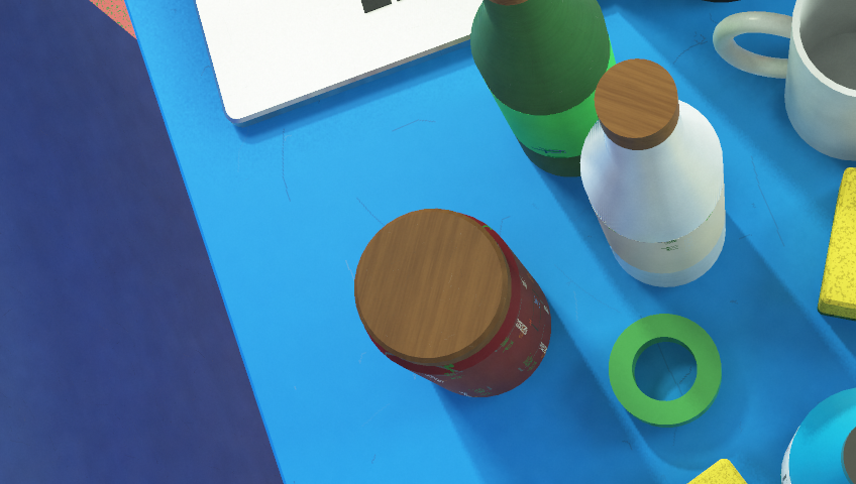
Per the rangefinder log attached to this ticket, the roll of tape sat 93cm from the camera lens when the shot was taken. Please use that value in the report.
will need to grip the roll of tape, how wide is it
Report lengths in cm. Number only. 7.2
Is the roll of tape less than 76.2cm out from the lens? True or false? false
